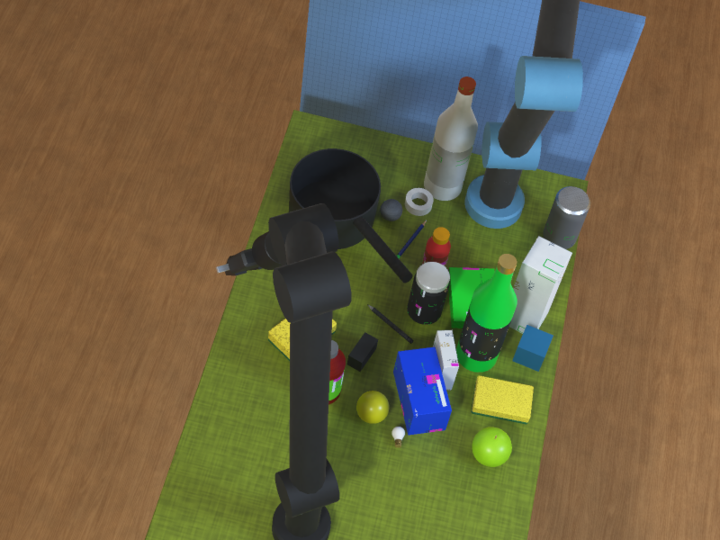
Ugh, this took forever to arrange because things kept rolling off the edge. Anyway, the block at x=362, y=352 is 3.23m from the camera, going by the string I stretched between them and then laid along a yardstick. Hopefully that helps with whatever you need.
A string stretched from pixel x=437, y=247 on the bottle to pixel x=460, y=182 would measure 0.28m.
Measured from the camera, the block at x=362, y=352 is 3.23m away.
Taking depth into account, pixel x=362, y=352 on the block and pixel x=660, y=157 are 2.48m apart.
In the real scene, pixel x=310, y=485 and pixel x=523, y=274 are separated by 0.78m, point to point.
